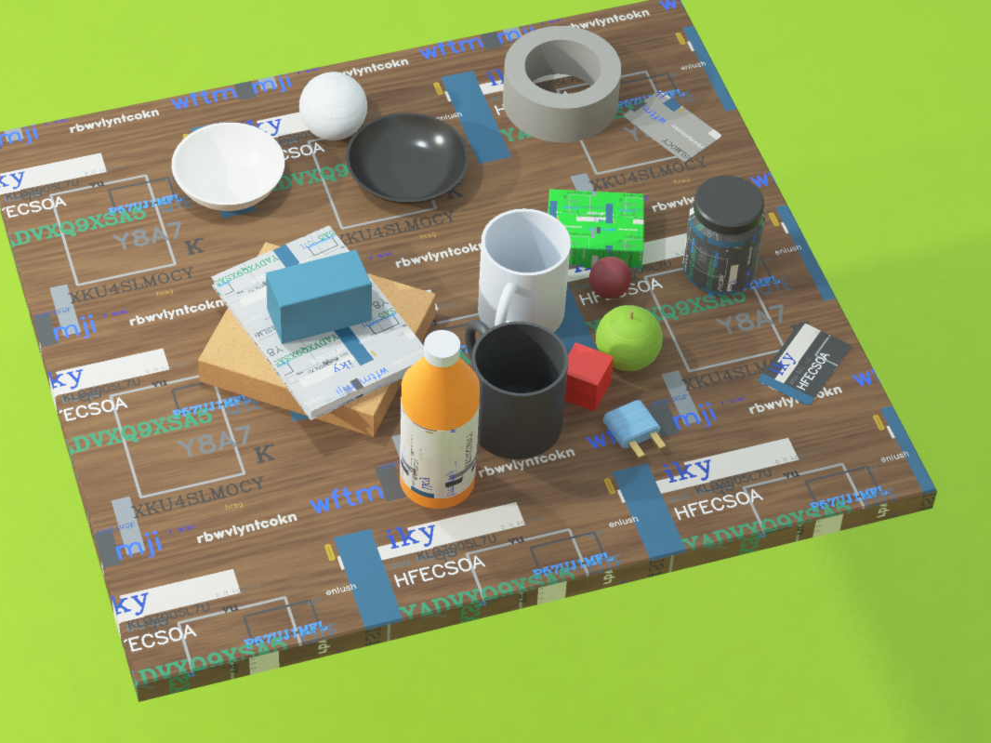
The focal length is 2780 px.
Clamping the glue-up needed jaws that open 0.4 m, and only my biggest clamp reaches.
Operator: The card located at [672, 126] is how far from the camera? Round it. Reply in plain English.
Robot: Around 2.8 m.
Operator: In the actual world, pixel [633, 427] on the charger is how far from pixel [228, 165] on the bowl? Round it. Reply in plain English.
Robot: They're about 0.5 m apart.
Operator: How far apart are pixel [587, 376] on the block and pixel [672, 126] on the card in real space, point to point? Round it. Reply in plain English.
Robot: Close to 0.4 m.
